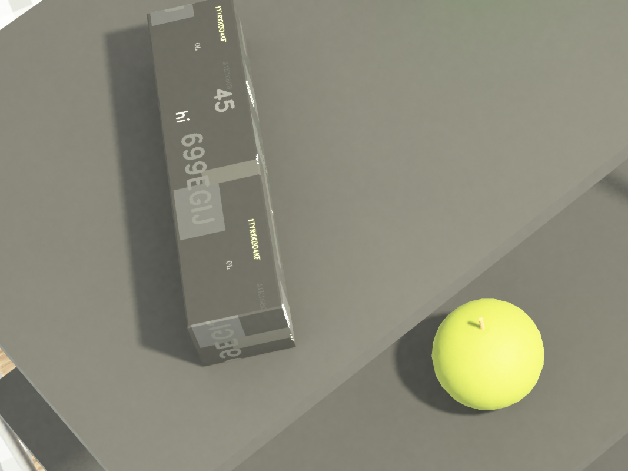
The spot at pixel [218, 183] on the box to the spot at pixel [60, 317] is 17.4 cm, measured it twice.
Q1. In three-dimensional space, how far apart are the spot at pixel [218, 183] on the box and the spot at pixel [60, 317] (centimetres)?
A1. 17.4 cm

